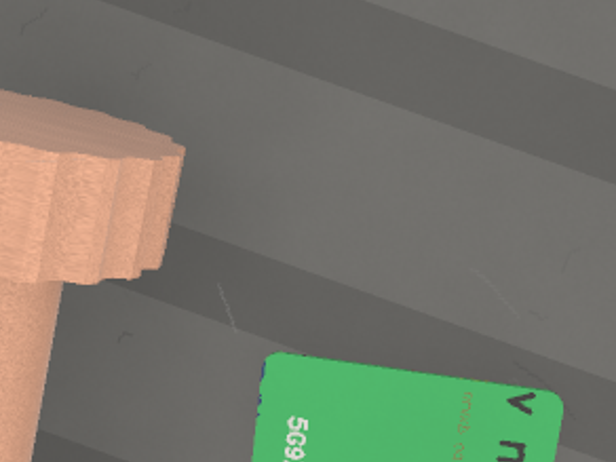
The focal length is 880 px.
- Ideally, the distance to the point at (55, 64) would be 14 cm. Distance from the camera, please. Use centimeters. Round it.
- It's 15 cm away.
